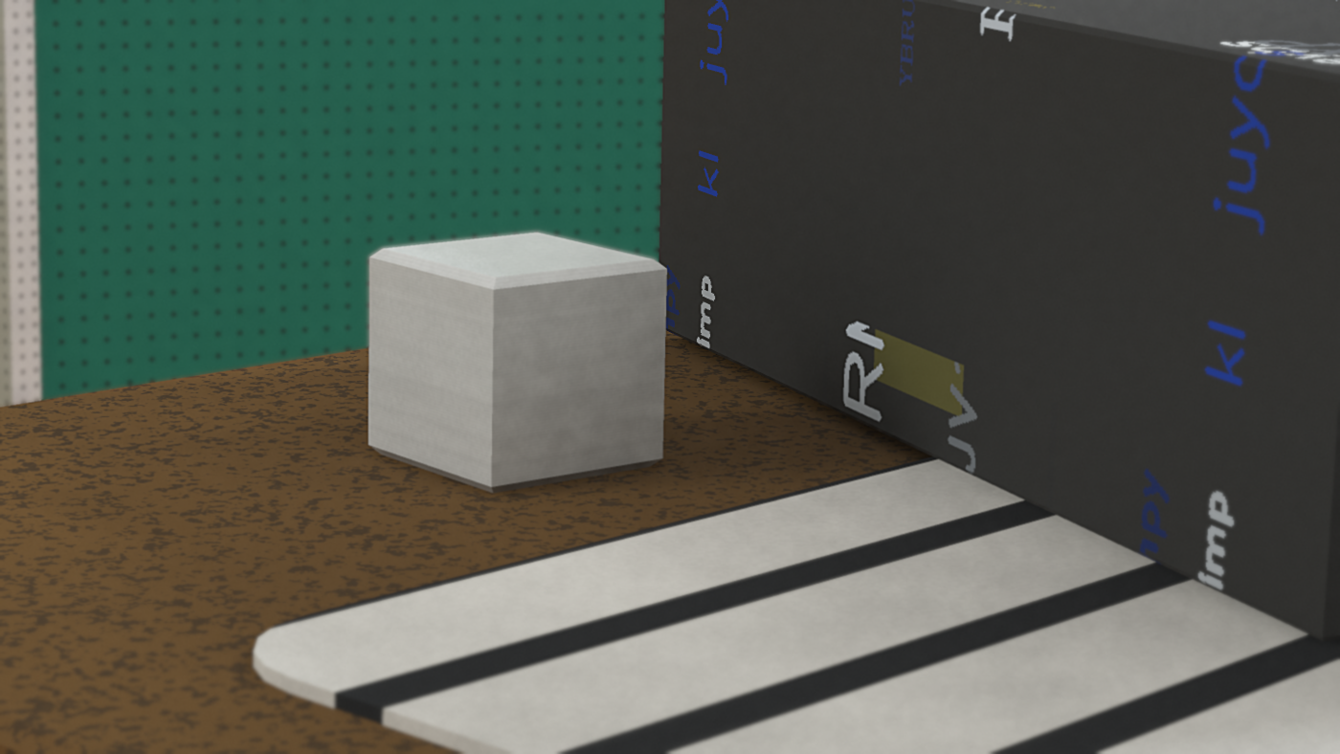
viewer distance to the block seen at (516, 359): 0.4 metres
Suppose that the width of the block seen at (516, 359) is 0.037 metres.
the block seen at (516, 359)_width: 0.037 metres
